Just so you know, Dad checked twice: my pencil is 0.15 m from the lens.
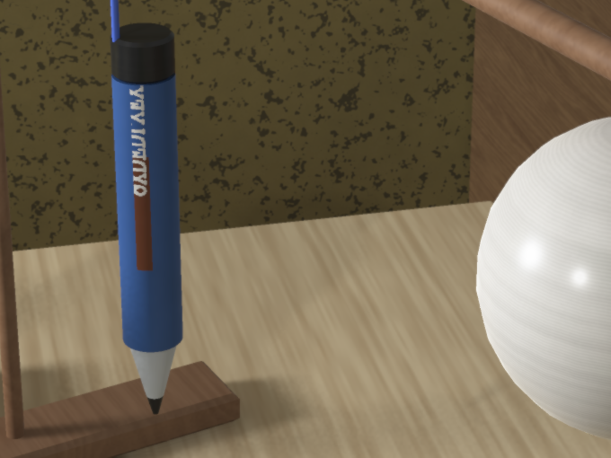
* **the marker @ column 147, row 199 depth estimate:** 0.514 m.
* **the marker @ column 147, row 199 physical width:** 0.017 m.
